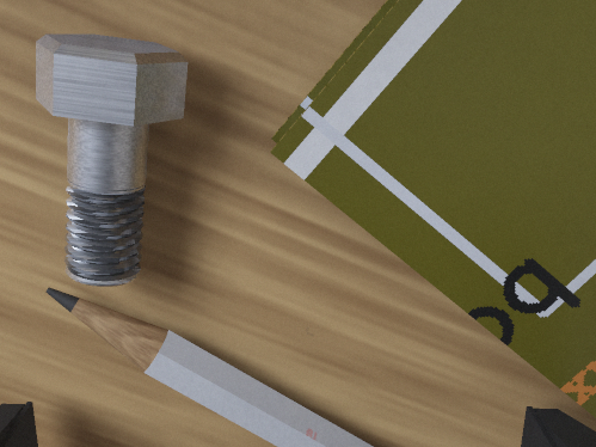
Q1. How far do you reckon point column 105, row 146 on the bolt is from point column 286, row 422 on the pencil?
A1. 5.7cm

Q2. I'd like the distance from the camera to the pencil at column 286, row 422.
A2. 12cm

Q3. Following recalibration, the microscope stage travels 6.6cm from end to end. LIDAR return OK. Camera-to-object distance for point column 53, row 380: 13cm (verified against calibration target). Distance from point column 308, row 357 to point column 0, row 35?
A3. 7.6cm

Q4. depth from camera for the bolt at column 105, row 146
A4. 10cm

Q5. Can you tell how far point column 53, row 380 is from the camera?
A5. 13cm

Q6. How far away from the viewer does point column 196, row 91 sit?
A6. 11.3cm

